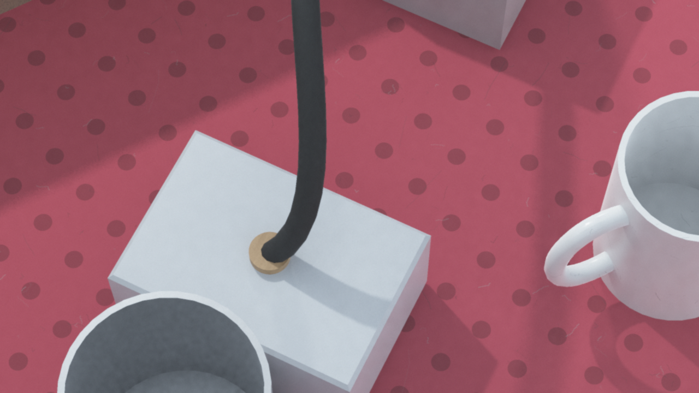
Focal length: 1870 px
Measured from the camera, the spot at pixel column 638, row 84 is 960mm away.
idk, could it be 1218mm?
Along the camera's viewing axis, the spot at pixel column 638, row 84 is 960mm out.
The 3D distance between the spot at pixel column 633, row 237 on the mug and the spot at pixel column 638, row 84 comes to 138mm.
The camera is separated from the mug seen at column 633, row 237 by 847mm.
